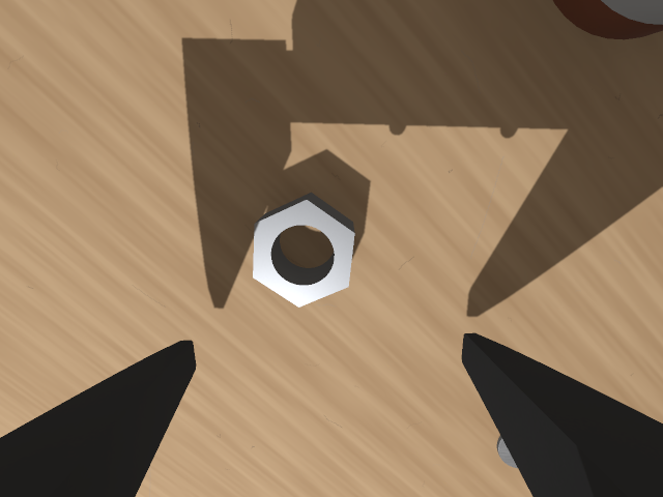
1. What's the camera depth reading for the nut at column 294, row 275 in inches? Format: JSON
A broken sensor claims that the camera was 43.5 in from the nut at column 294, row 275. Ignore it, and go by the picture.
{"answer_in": 4.9}
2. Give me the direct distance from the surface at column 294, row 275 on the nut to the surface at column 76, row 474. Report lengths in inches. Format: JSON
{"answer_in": 3}
